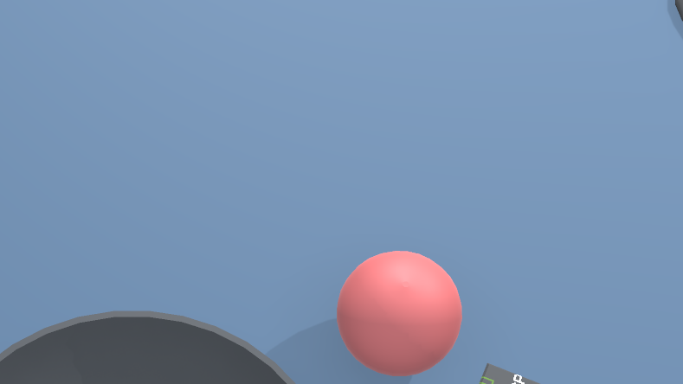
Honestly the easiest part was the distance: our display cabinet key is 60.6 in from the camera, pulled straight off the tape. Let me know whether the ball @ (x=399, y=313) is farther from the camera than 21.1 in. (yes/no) yes
